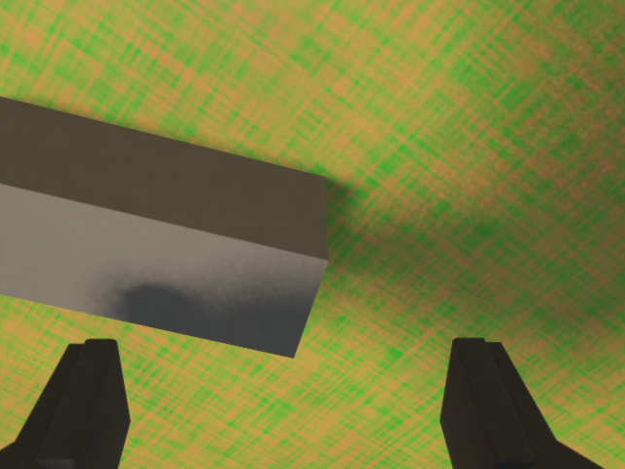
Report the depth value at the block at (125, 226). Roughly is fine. around 0.14 meters
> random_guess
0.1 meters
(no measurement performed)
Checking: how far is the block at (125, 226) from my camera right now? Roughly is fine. around 0.14 meters
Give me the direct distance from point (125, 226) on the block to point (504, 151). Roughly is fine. around 0.1 meters
